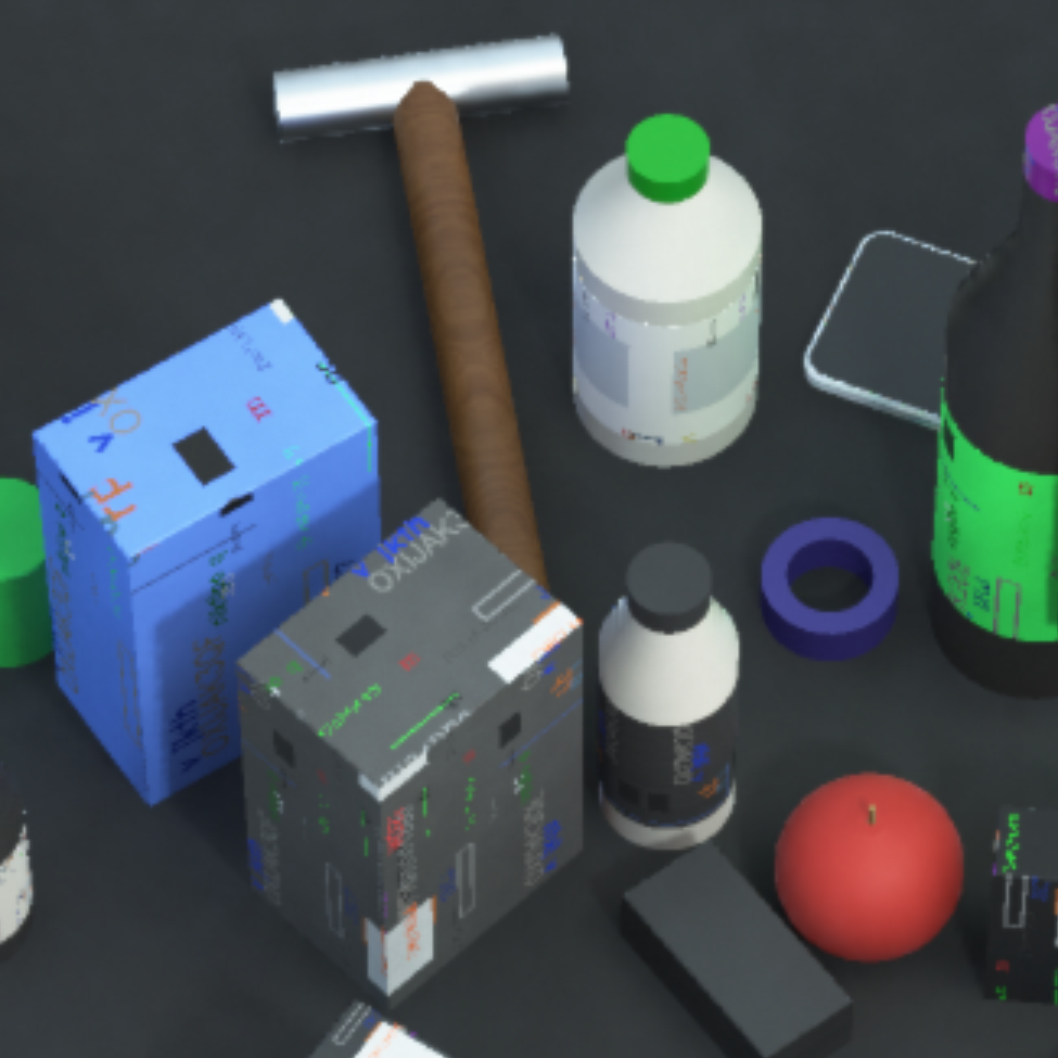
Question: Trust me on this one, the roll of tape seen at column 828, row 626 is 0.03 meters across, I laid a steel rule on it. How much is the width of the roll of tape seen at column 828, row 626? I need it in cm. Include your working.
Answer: True span ≈ 3.0 cm, as given
Answer: 3.0 cm
